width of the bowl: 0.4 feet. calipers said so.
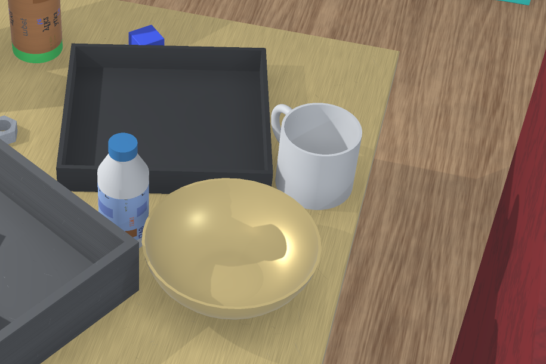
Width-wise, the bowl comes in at 0.4 feet.
